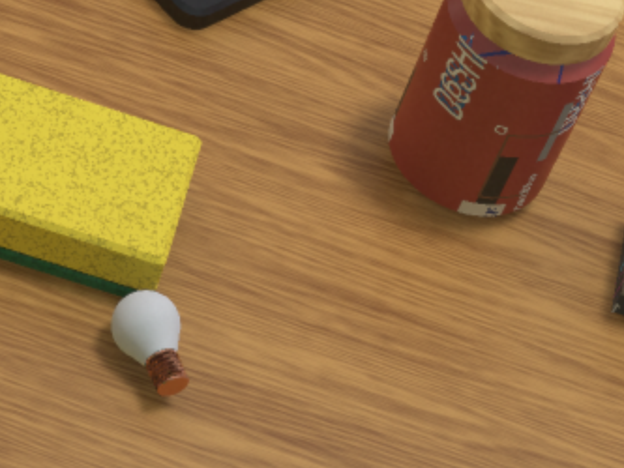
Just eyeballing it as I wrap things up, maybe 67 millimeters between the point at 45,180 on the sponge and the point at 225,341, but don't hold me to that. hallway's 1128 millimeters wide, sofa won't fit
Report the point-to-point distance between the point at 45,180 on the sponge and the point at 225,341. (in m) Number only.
0.085
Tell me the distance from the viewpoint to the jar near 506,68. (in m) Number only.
0.878
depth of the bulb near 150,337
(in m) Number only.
0.848
